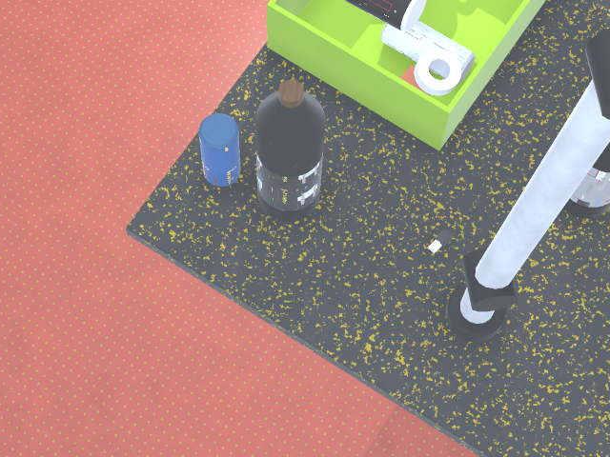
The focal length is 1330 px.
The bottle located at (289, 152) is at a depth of 1.7 m.
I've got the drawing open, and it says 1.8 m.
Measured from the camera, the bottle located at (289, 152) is 1.8 m away.
